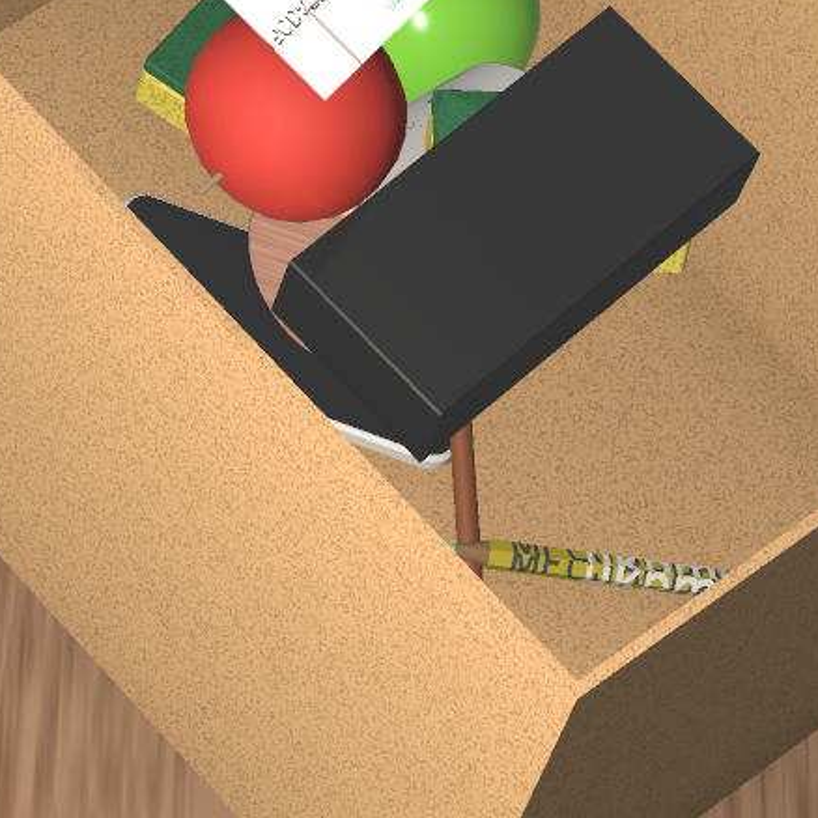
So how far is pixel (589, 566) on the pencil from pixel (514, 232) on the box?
20cm
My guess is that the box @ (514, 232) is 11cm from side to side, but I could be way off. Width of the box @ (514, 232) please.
8cm
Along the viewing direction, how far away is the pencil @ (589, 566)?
214cm
